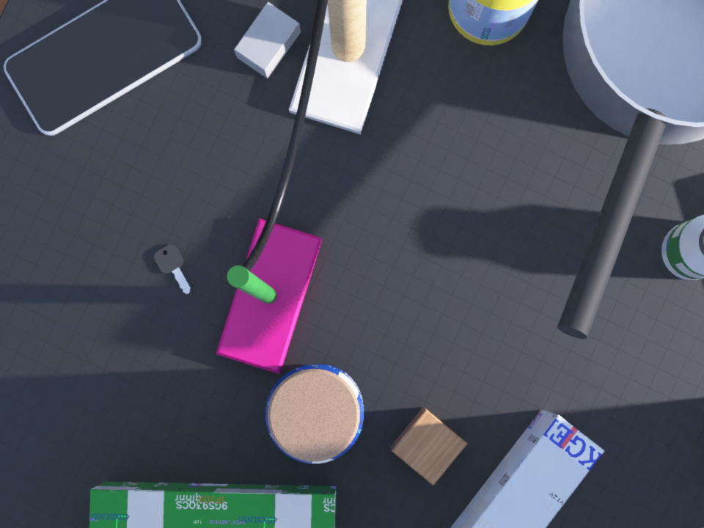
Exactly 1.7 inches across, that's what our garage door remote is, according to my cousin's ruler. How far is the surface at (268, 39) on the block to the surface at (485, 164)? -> 7.6 inches.
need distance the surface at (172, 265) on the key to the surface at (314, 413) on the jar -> 7.4 inches.
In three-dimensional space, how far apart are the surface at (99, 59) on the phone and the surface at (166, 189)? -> 4.5 inches.
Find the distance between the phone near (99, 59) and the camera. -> 40.2 inches.
